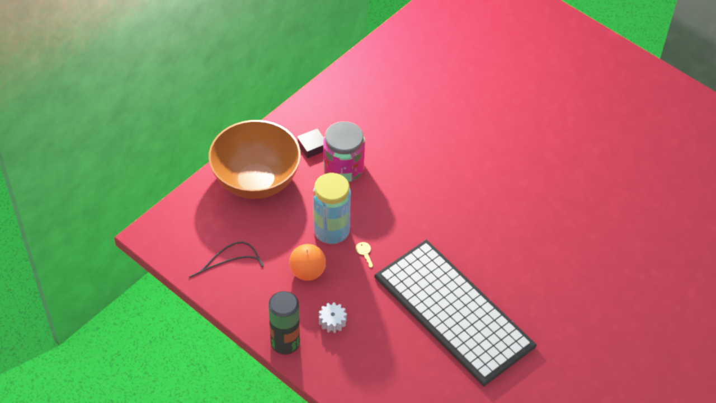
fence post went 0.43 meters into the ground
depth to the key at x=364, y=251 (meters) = 2.53
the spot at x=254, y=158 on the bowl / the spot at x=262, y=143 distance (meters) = 0.03
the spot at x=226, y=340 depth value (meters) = 3.28
